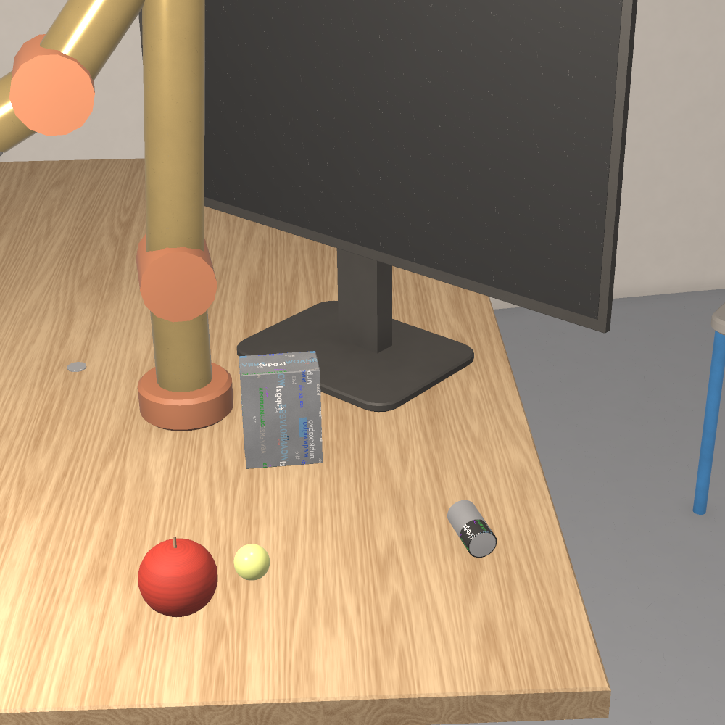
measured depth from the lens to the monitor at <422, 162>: 49.6 inches
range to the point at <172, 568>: 39.4 inches
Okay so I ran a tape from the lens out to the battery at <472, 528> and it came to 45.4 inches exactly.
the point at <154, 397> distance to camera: 53.2 inches
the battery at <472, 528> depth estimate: 45.4 inches
